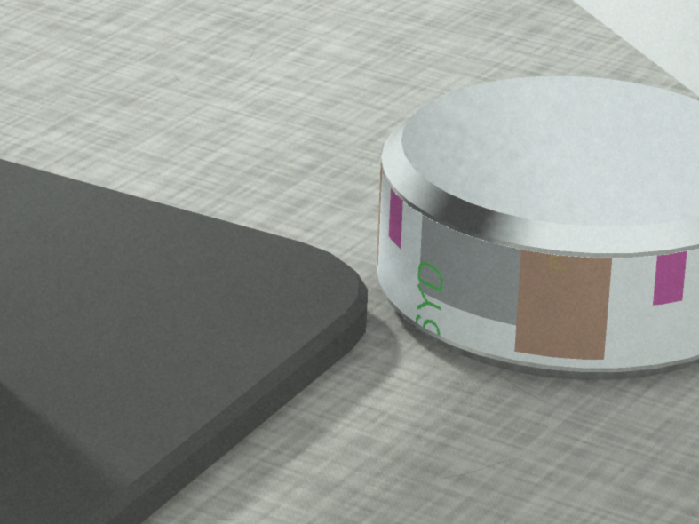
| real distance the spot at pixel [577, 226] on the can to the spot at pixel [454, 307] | 0.033 m. |
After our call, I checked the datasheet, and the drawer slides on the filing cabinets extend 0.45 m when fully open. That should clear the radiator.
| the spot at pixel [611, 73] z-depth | 0.754 m. |
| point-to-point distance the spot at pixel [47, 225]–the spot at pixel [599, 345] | 0.126 m. |
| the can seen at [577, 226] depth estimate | 0.592 m. |
